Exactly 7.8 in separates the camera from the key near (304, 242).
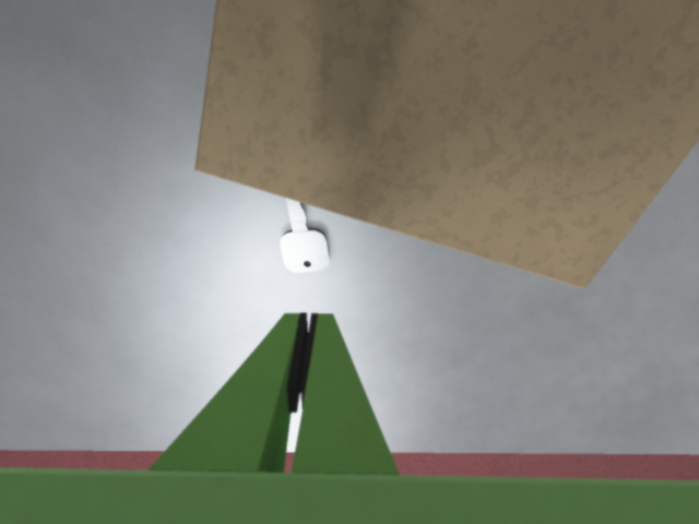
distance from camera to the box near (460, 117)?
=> 4.4 in
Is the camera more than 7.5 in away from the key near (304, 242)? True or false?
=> True
